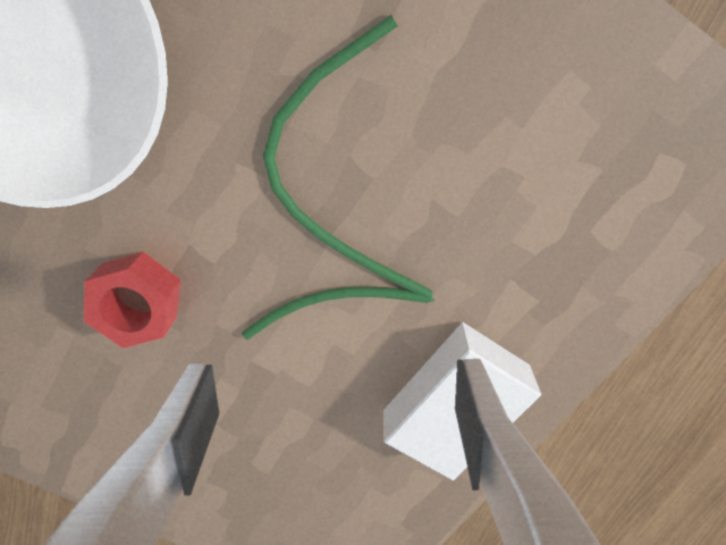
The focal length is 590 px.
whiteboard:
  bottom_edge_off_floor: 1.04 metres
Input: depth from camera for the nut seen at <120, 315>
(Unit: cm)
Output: Seen from the camera, the nut seen at <120, 315> lies at a depth of 29.6 cm.
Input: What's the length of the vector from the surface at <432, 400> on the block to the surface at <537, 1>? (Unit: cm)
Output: Straight-line distance, the surface at <432, 400> on the block to the surface at <537, 1>: 18.4 cm.
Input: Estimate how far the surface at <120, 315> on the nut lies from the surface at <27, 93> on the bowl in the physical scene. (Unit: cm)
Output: The Euclidean distance from the surface at <27, 93> on the bowl to the surface at <120, 315> on the nut measures 10.9 cm.
